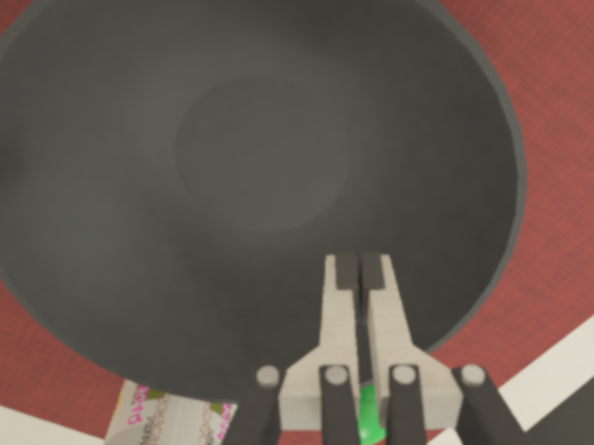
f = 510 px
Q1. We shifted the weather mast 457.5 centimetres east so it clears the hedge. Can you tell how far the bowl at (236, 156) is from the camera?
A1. 21.8 centimetres

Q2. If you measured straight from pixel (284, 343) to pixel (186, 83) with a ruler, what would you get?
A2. 12.3 centimetres

